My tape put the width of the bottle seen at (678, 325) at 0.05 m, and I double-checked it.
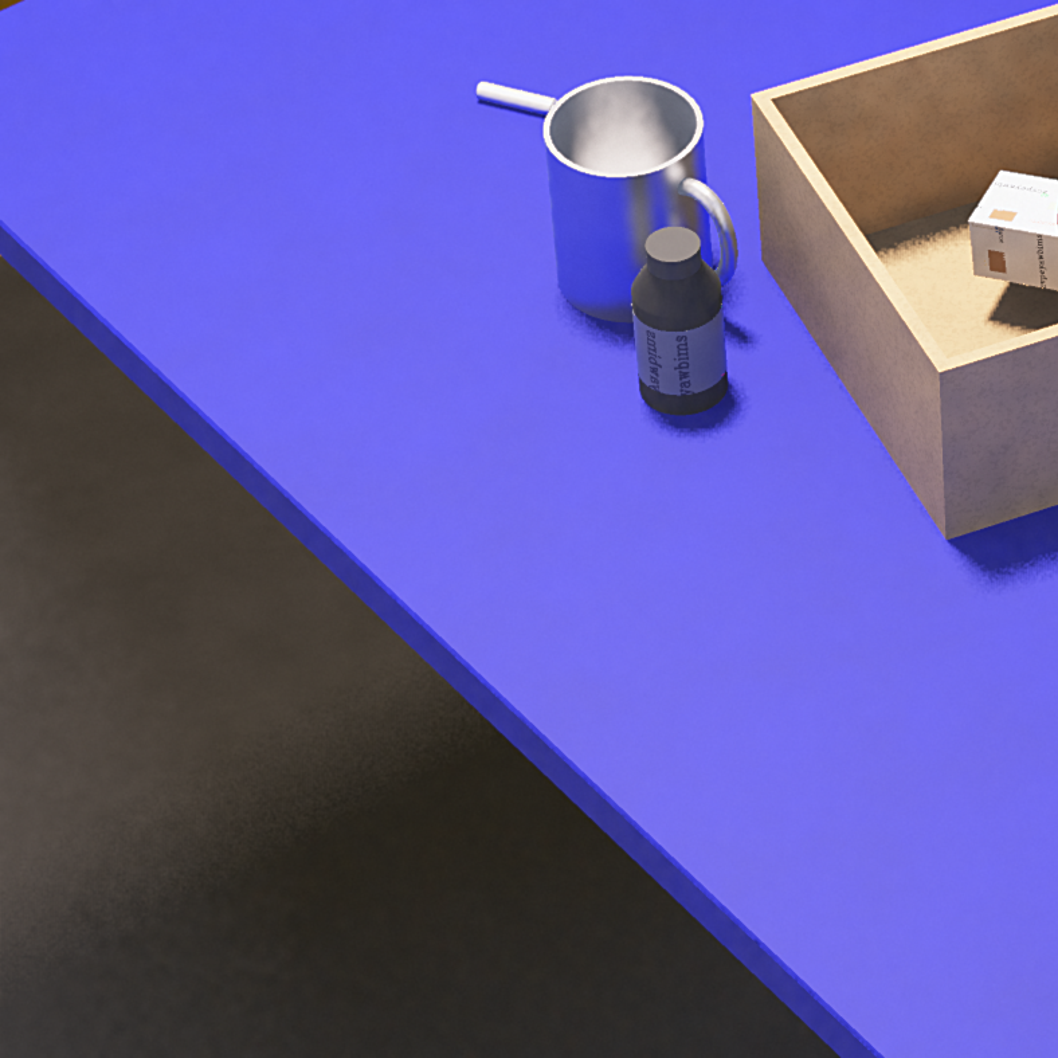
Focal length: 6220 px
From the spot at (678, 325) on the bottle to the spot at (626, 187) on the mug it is 0.09 m.
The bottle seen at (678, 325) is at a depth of 3.5 m.
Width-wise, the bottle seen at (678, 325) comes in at 0.05 m.
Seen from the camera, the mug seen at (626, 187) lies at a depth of 3.54 m.
